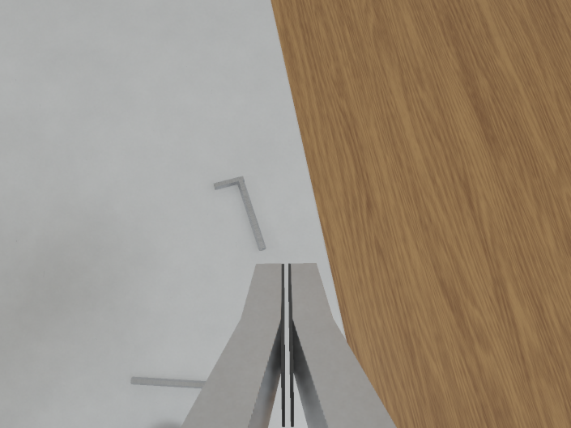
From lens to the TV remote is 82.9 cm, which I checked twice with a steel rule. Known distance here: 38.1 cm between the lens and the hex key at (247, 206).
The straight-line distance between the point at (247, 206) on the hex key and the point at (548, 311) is 128.2 cm.
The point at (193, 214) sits 37.8 cm from the camera.
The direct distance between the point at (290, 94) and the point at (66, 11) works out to 23.9 cm.
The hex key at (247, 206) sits 38.1 cm from the camera.
